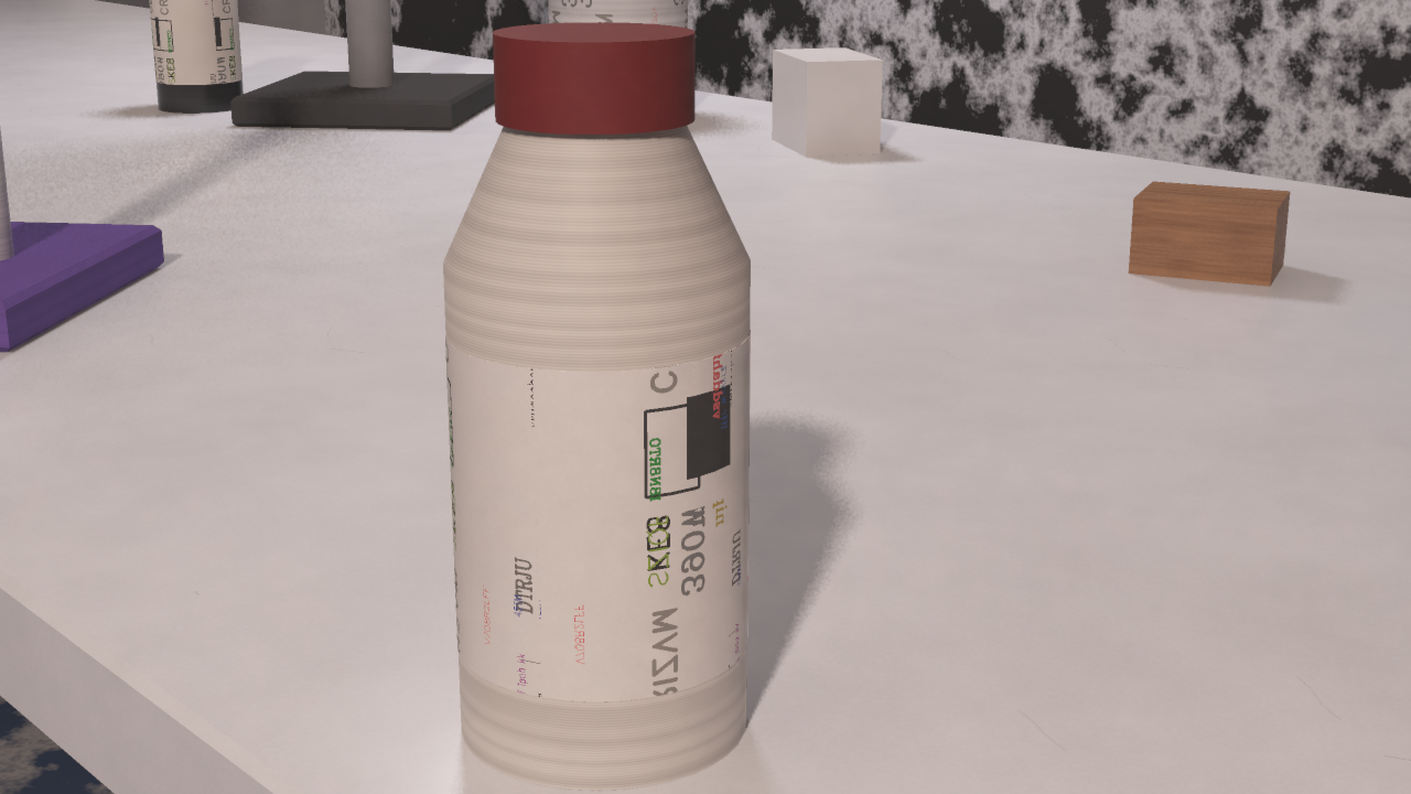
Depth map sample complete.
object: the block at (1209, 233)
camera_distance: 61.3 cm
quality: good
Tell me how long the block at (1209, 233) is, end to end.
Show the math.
Distance ≈ 61.3 cm (your figure)
Opposite edges: (1132, 226), (1285, 239)
Size in pixels = √((1285 - 1132)² + (239 - 226)²) = 154 px
Focal length ≈ 1850 px
Physical size = distance × size in pixels / focal length = 61.3 × 154 / 1850 = 5.1 cm
